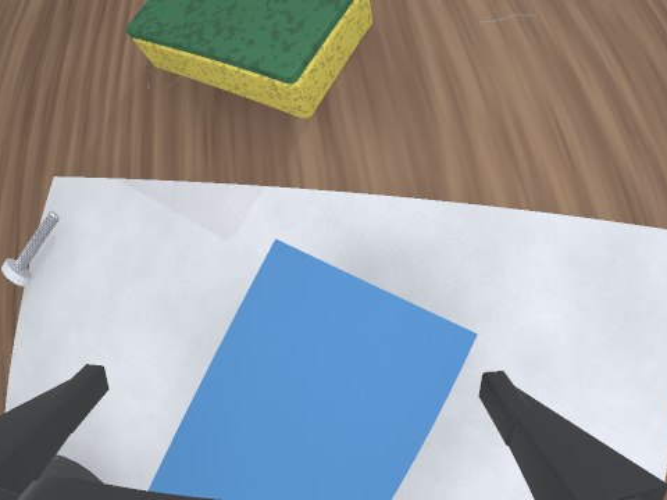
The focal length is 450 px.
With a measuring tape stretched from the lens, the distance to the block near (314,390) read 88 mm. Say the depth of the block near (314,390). 88 mm
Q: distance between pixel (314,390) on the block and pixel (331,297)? 20 mm
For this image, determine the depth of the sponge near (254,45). 124 mm
